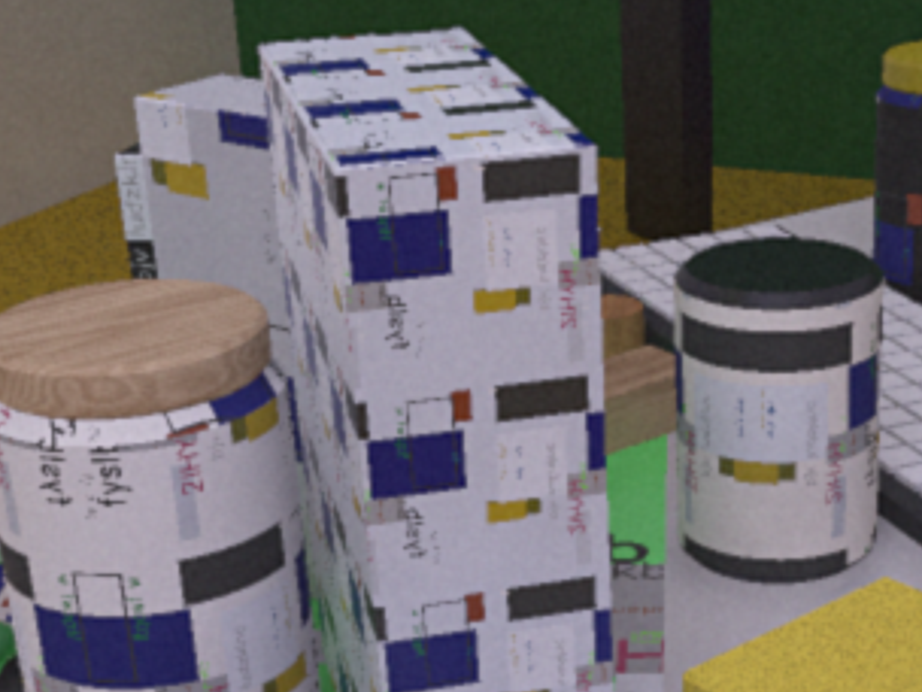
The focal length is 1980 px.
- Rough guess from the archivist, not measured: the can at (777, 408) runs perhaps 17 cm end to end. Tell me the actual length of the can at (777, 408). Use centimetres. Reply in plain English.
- The span of the can at (777, 408) along its longest direction is 12.4 cm.
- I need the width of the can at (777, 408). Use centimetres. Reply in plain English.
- The width of the can at (777, 408) is 7.1 cm.
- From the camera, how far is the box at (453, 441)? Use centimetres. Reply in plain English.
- The distance between the lens and the box at (453, 441) is 49.1 cm.
